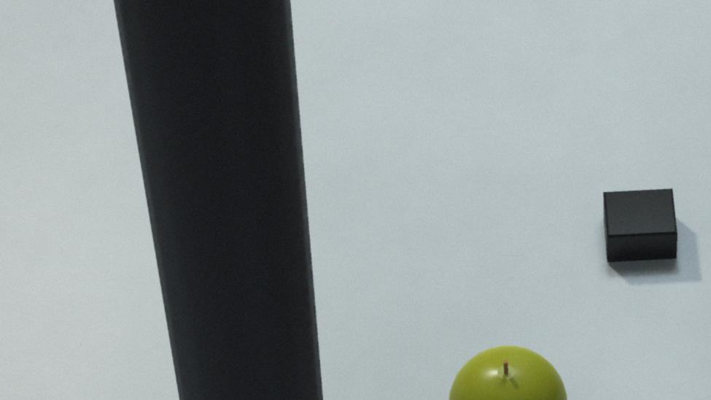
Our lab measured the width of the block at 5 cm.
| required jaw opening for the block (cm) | 5 |
